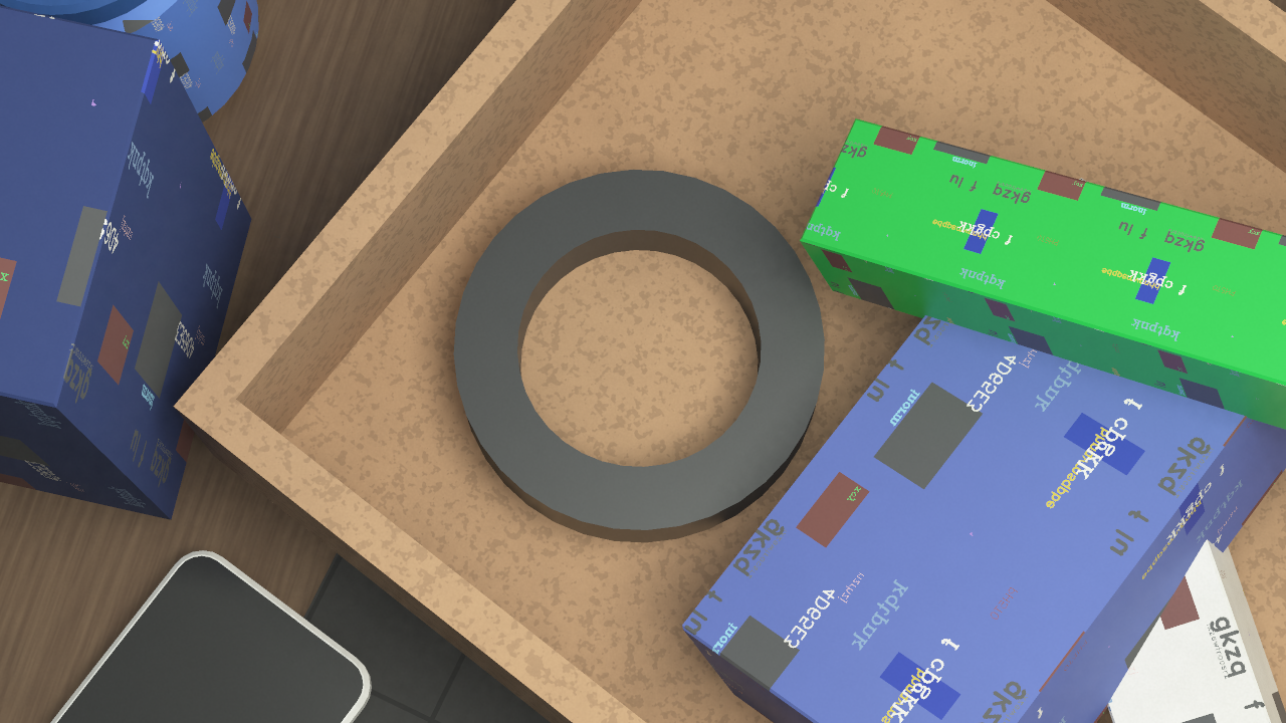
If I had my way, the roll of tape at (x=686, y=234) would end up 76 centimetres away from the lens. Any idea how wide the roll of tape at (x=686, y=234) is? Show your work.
Distance from the camera ≈ 83.2 cm
Edges: (465, 409), (817, 301)
Apparent span = √((817 - 465)² + (409 - 301)²) = 368 px
Focal length ≈ 2670 px
Actual span = distance from the camera × apparent span / focal length = 83.2 × 368 / 2670 = 11.5 cm
